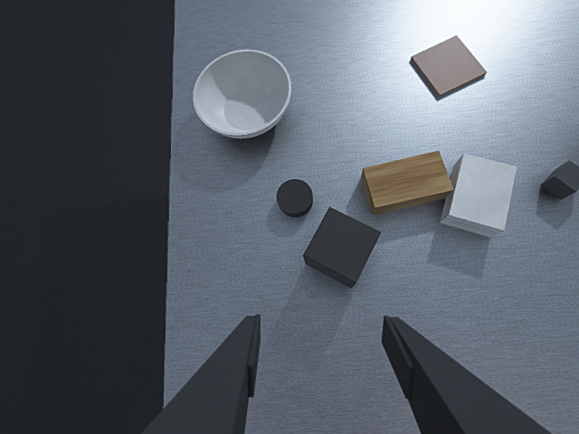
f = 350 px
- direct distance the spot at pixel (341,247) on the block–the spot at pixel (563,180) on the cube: 9.5 in
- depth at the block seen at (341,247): 12.8 in
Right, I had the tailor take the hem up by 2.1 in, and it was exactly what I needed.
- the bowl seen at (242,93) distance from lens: 17.5 in
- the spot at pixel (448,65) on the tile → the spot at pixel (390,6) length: 4.7 in
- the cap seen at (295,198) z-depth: 15.1 in
